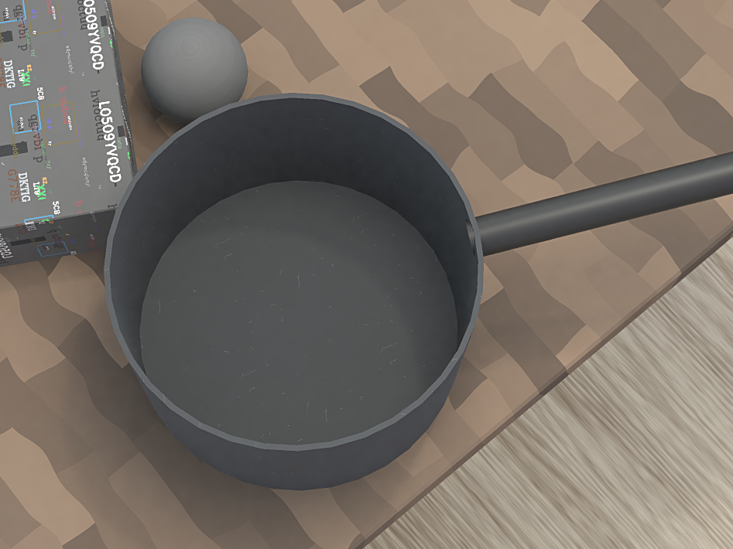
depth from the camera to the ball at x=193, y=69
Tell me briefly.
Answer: Roughly 939 mm.
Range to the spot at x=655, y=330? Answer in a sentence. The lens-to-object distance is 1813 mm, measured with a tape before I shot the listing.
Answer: You said it's 1813 mm.
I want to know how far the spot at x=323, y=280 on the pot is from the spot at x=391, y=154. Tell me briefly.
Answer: Straight line: 100 mm.
